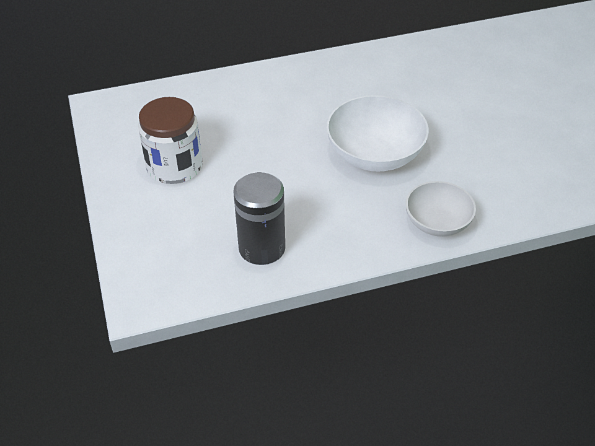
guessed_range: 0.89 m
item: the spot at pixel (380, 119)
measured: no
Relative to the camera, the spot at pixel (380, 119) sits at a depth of 1.298 m.
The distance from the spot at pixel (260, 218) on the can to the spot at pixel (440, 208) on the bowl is 0.295 m.
